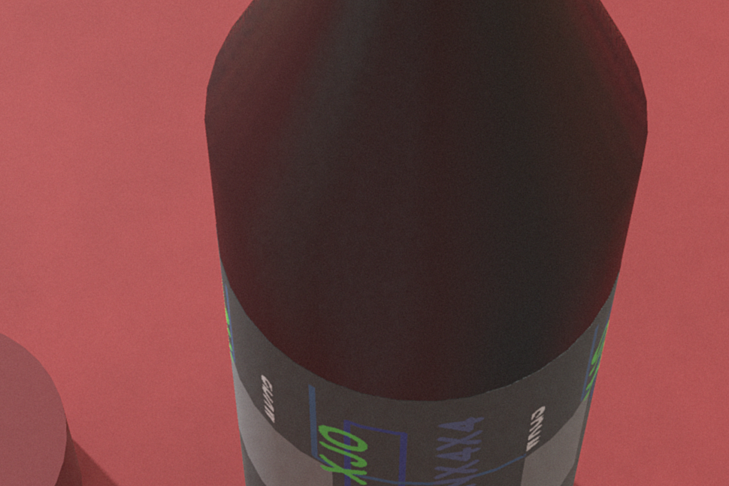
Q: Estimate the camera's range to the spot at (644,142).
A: 364 millimeters
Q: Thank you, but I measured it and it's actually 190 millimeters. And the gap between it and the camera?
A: 190 millimeters
